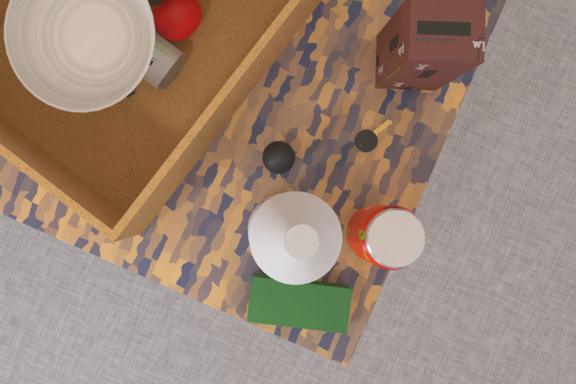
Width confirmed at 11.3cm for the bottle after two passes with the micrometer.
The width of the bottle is 11.3cm.
